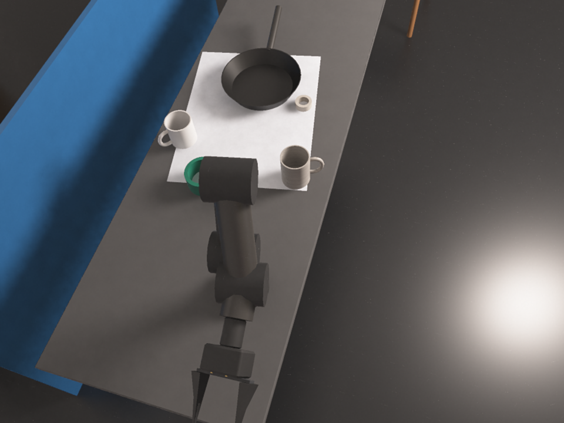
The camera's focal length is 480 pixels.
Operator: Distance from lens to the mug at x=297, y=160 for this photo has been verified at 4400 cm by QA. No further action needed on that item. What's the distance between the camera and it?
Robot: Roughly 129 cm. The 4400 cm figure must have the wrong number or unit.
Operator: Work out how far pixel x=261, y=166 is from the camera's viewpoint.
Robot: 132.3 cm
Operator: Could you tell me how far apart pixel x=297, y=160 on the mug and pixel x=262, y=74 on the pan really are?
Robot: 36.5 cm
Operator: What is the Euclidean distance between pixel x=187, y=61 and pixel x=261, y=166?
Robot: 106.9 cm
